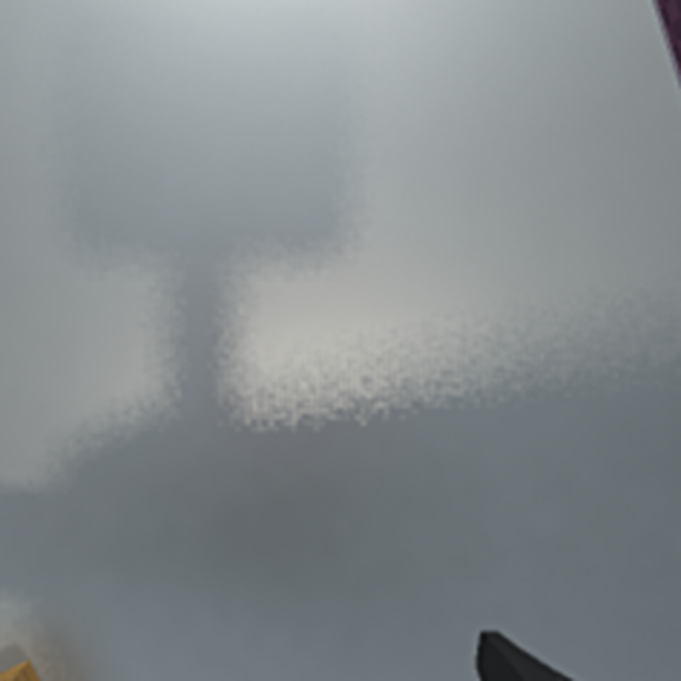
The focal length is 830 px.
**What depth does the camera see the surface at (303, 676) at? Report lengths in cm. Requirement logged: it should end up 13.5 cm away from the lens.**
About 18.5 cm

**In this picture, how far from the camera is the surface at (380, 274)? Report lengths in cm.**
About 18.9 cm

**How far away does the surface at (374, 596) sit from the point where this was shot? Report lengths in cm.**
About 18.7 cm

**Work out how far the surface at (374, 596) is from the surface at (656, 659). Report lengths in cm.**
About 6.5 cm

